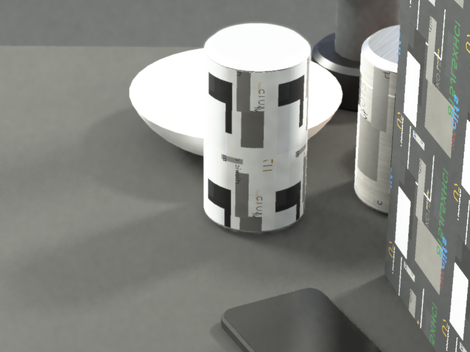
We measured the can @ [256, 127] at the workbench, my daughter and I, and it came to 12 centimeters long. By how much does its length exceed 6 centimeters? It works out to 6 centimeters.
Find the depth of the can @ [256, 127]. 95.7 centimeters from the camera.
